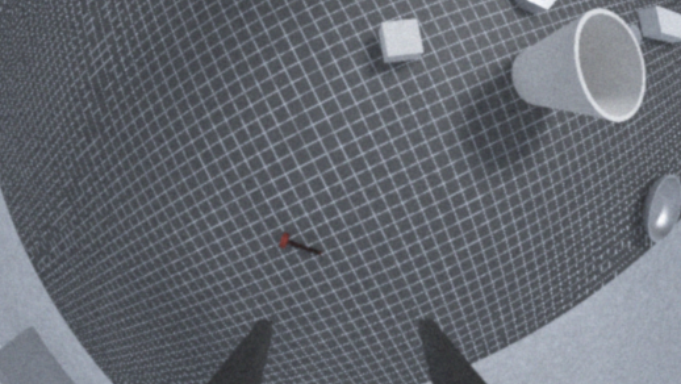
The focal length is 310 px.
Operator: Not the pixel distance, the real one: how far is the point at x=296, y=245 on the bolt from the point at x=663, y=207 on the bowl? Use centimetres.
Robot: approx. 47 cm
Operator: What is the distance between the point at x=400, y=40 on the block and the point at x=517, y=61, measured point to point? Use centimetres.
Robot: approx. 11.2 cm
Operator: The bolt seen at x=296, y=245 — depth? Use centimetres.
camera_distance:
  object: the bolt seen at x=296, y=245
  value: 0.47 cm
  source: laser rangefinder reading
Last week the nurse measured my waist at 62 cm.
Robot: About 27 cm, going by the photo. Is 0.47 cm a typo?
